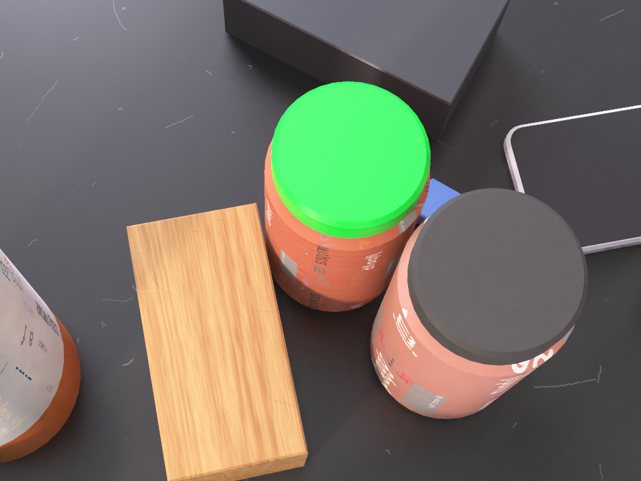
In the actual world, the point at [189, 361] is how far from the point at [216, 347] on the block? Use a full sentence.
A string stretched from the point at [216, 347] on the block to the point at [189, 361] would measure 12 mm.
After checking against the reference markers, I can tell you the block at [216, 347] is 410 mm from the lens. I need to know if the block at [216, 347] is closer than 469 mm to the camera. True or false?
true
